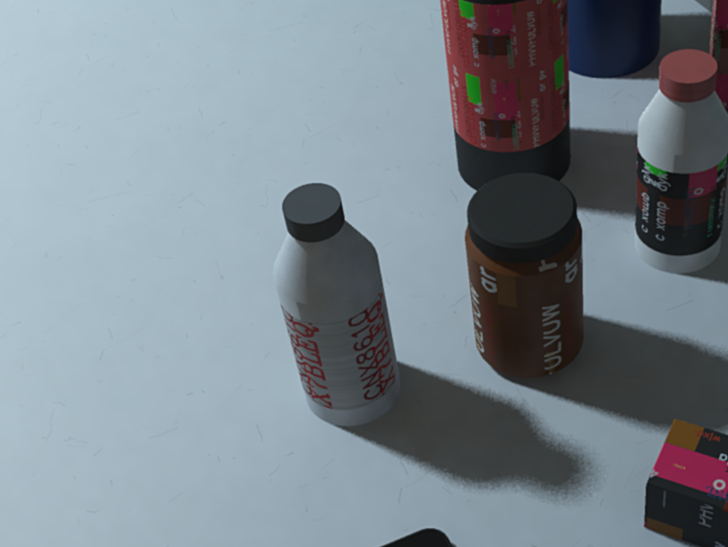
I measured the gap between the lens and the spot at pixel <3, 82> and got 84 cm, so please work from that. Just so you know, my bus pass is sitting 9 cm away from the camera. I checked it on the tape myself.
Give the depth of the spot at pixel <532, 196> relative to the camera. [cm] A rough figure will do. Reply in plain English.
The camera is 56 cm from the spot at pixel <532, 196>.
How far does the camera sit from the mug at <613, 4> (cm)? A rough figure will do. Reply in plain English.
72 cm.
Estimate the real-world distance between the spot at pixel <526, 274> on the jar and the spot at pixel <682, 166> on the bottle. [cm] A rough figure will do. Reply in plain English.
It comes to 10 cm.
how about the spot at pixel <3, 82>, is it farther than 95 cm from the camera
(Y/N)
N
